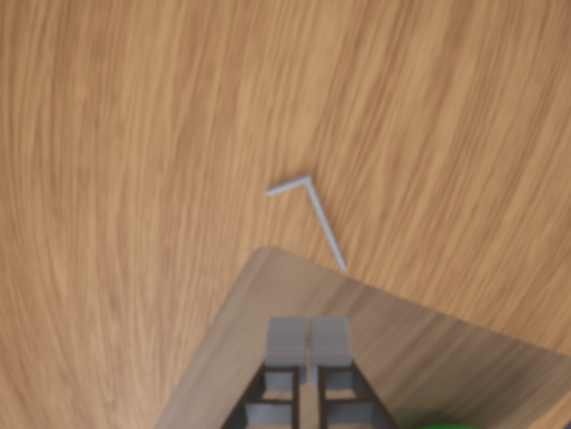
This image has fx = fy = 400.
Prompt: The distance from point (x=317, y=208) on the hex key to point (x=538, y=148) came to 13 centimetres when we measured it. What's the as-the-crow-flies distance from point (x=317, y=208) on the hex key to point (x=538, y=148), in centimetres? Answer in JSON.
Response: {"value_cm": 13}

